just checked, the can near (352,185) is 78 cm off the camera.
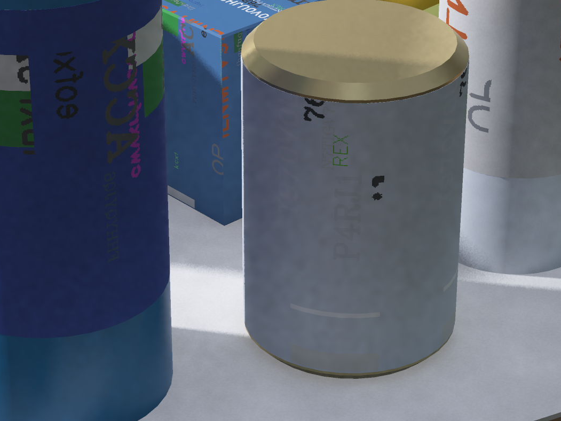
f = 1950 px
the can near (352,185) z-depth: 78 cm.
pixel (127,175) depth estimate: 74.8 cm.
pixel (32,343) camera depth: 76.8 cm.
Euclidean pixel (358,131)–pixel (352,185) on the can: 2.4 cm.
